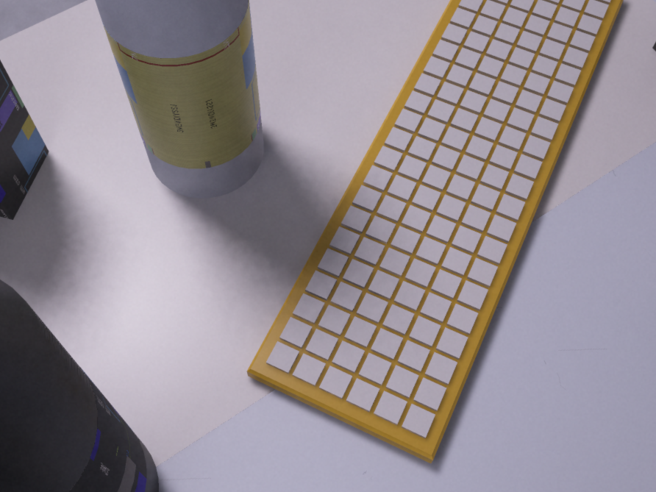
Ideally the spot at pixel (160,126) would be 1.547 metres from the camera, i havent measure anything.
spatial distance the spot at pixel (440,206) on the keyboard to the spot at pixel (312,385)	0.159 metres
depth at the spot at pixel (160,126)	0.51 metres
